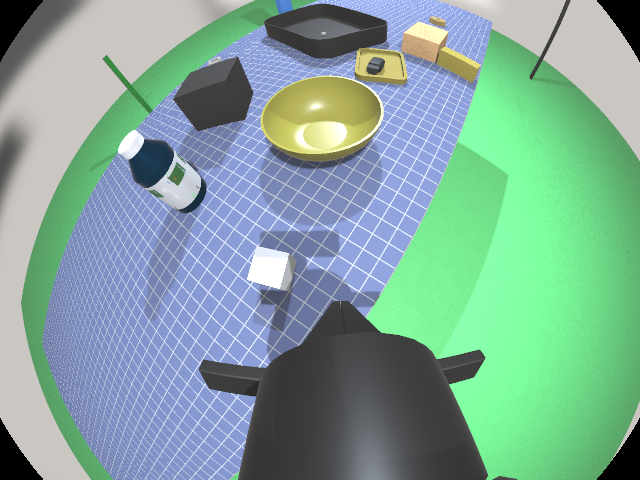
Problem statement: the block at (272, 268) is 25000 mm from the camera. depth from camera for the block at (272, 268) 25000 mm can't be right. It looks like about 205 mm.
